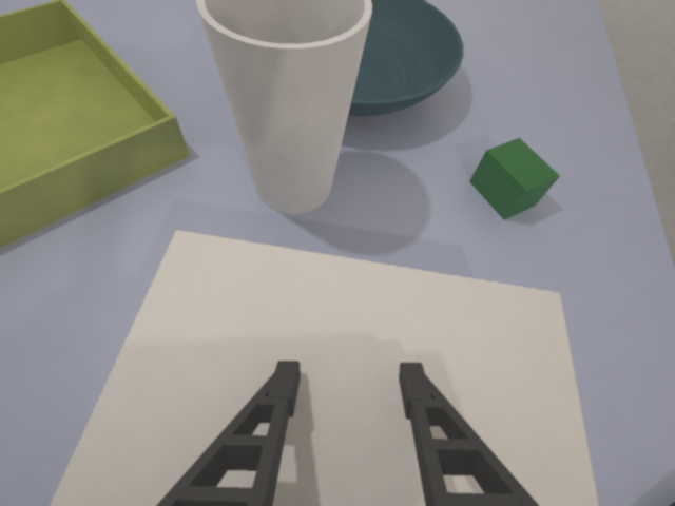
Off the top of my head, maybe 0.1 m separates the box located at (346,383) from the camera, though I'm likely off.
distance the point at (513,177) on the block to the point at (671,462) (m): 0.16
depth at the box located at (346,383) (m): 0.13
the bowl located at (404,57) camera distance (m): 0.32
